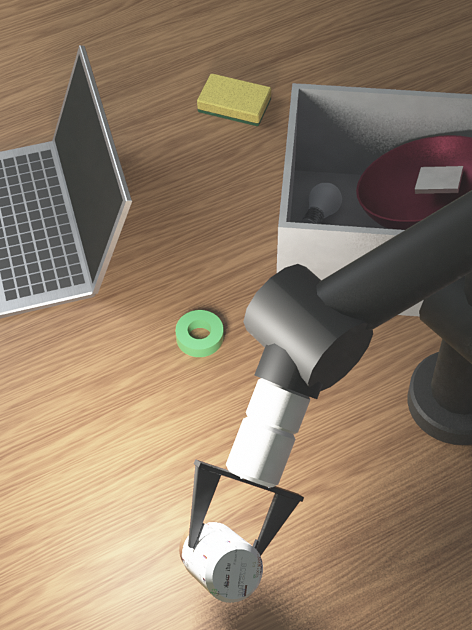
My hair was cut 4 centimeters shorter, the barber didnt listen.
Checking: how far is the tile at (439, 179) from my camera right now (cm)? 159 centimeters
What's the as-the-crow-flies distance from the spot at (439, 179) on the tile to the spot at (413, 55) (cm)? 37 centimeters
